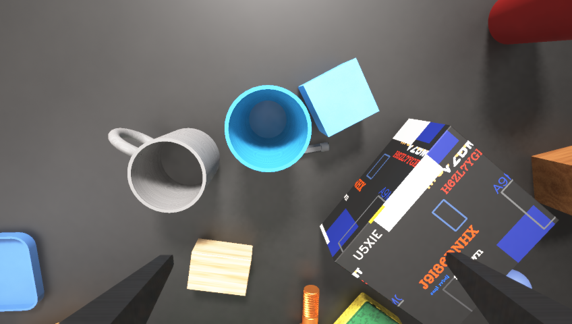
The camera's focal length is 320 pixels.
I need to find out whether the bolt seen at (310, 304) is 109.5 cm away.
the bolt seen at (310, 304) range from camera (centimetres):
38.6
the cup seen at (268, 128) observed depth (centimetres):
36.2
